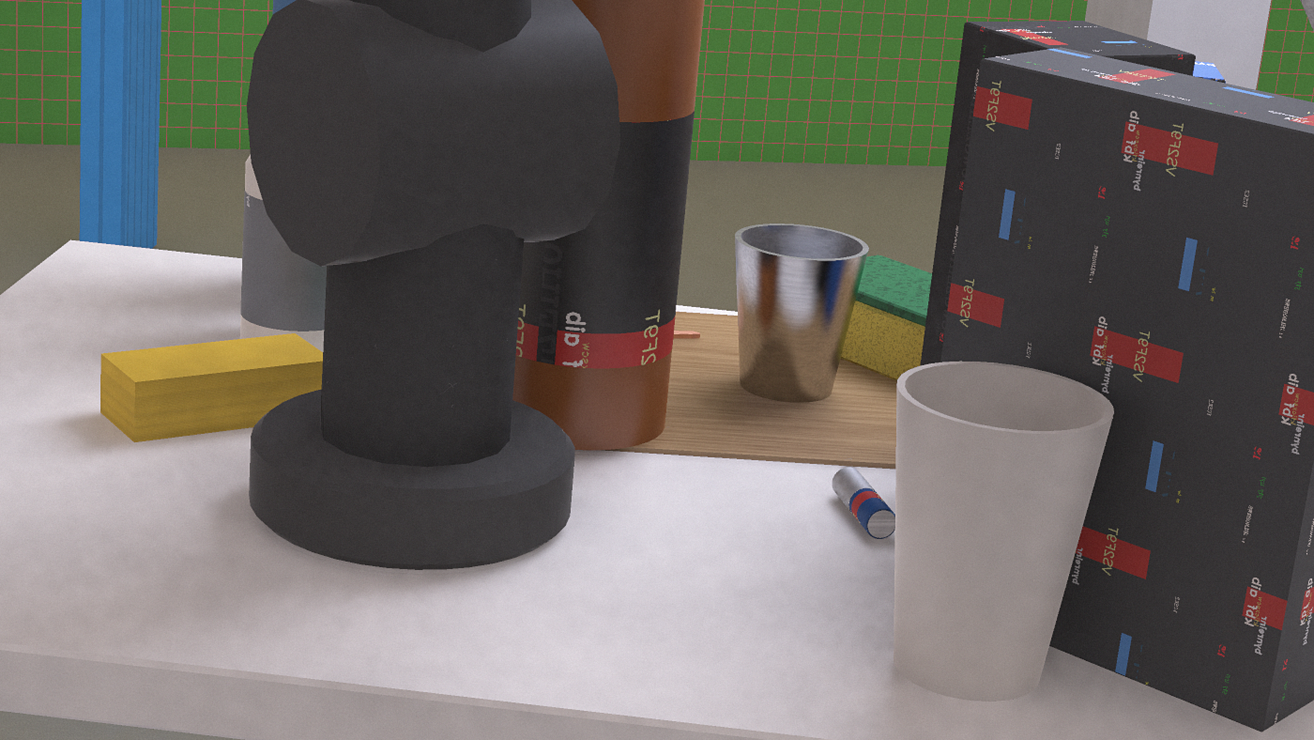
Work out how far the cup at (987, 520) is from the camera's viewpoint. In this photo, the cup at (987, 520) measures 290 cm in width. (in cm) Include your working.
290 cm can't be right, so I'll go by the picture.
Real size ≈ 6.7 cm
Edges: (896, 530), (1080, 532)
Size in the image = √((1080 - 896)² + (532 - 530)²) = 184 px
Focal length ≈ 2310 px
Depth = focal length · real size / size in the image = 2310 · 6.7 / 184 = 84.1 cm
